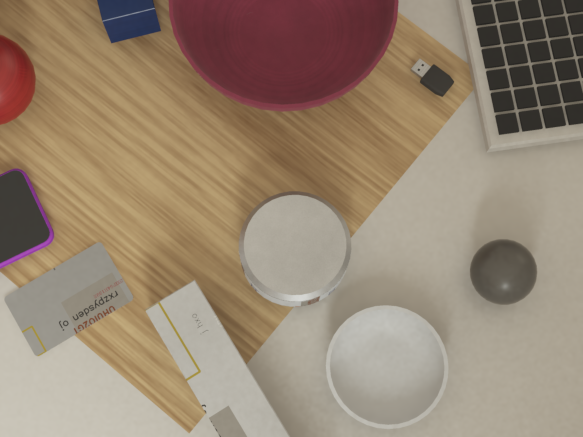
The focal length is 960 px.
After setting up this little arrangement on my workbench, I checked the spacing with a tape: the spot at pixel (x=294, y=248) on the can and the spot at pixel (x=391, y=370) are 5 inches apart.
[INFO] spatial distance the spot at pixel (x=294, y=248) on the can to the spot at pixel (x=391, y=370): 5 inches
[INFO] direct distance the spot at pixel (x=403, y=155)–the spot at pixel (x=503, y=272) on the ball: 6 inches
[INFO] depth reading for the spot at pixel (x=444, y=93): 33 inches
